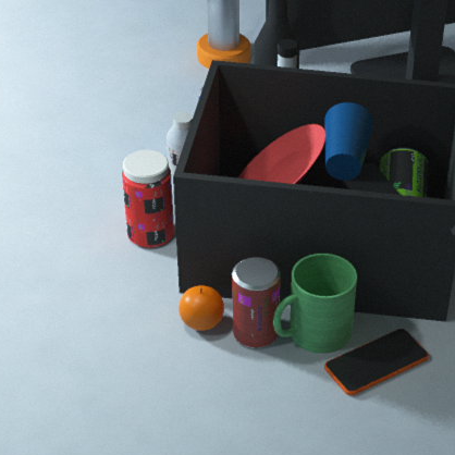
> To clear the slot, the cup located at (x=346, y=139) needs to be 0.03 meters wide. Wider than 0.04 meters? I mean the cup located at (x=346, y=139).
Yes.
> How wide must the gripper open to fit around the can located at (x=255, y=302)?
0.06 meters.
